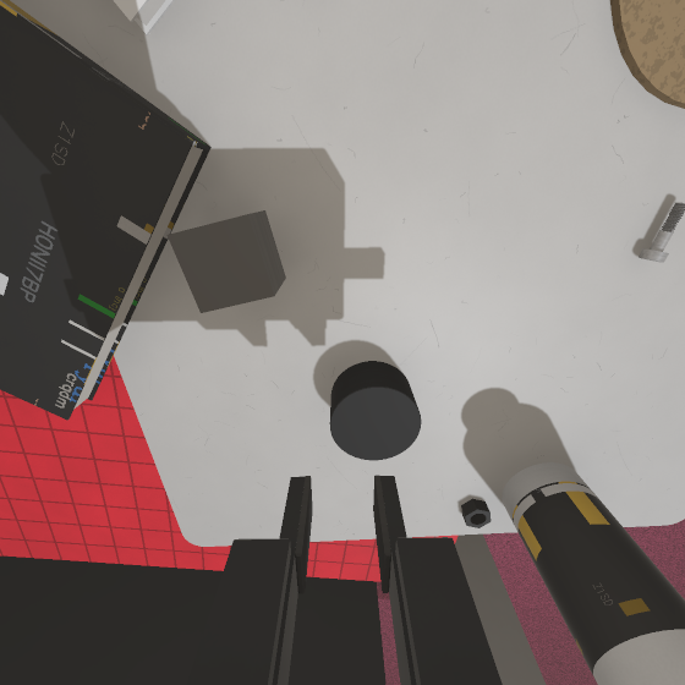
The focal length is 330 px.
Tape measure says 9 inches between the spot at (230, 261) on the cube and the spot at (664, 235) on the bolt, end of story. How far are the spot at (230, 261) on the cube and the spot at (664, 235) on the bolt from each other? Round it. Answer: 9 inches
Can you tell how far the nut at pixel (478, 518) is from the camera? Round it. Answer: Around 11 inches
